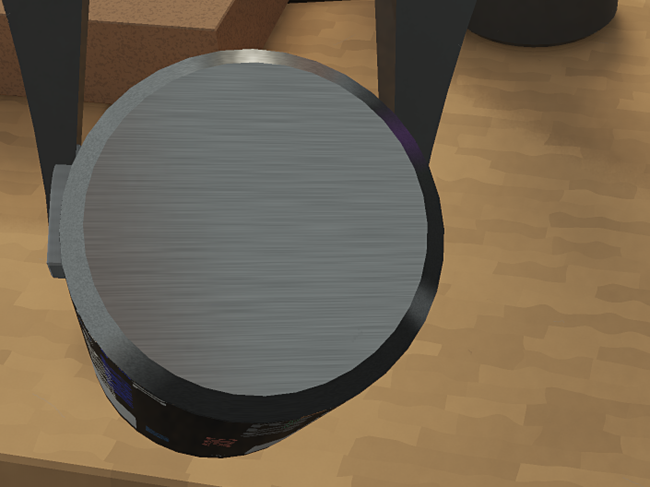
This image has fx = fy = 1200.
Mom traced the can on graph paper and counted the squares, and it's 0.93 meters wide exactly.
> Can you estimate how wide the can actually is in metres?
About 0.065 meters, going by the photo. Is 0.93 meters a typo?
